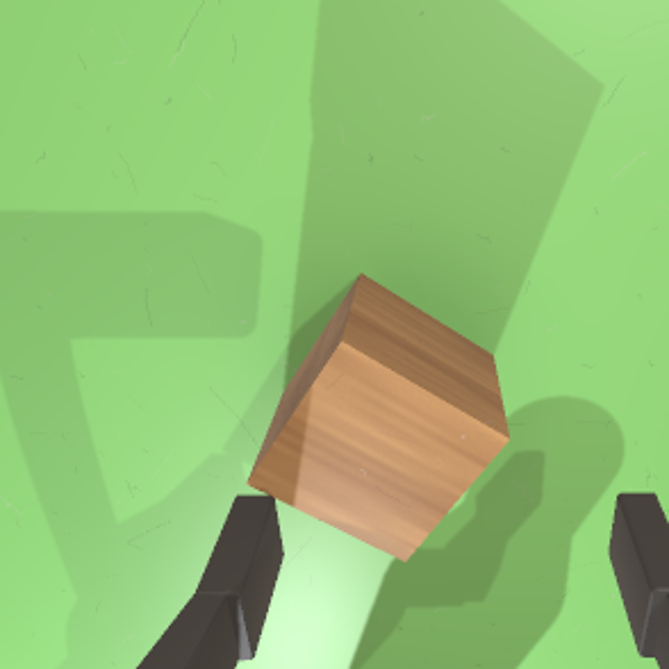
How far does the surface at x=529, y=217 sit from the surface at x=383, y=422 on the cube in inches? Approx. 2.9 in
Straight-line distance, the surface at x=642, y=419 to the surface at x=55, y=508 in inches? Approx. 8 in
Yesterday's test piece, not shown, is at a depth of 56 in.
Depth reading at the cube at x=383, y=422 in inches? Approx. 6.4 in
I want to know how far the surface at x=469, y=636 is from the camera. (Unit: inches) Approx. 9.9 in
